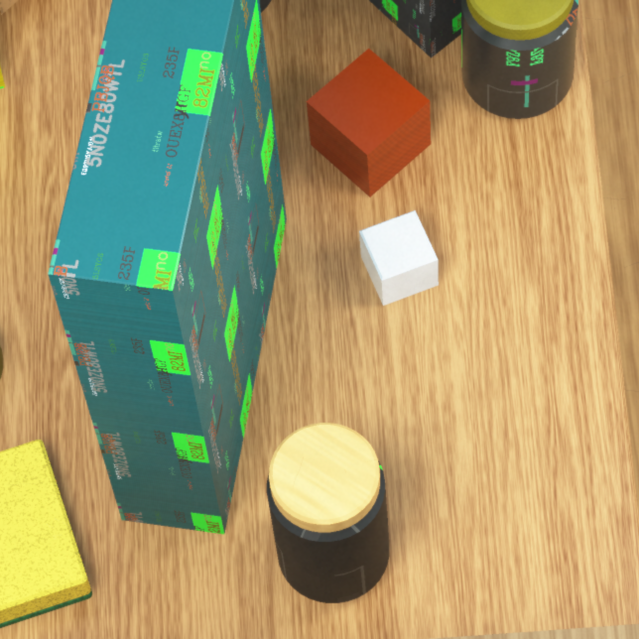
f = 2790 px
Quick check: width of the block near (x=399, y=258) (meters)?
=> 0.04 m
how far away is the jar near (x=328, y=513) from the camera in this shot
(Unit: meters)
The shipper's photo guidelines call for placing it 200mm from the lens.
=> 1.45 m
